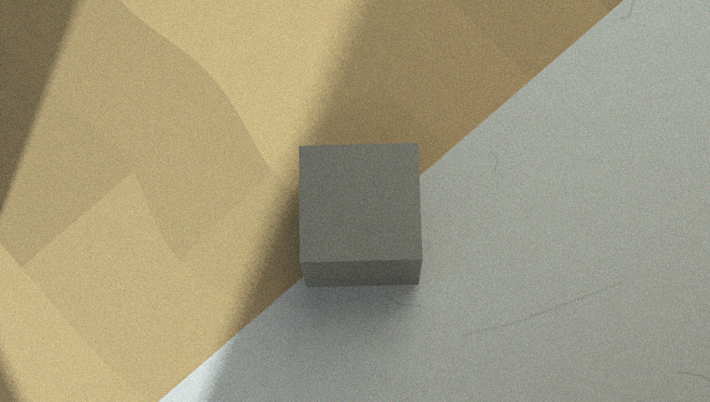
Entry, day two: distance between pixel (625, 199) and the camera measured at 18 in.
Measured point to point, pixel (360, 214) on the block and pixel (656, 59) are 5 in apart.
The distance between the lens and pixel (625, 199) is 18 in.
